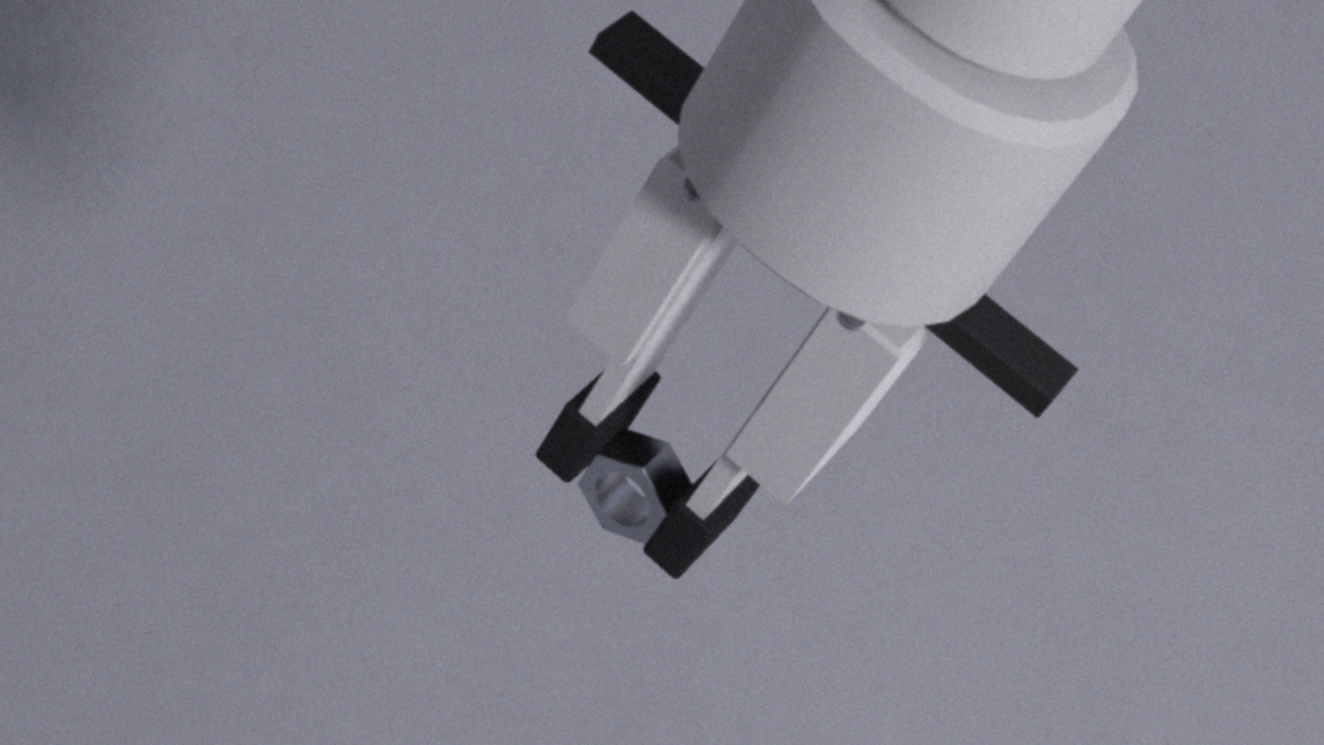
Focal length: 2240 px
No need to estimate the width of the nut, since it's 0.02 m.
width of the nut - 0.02 m
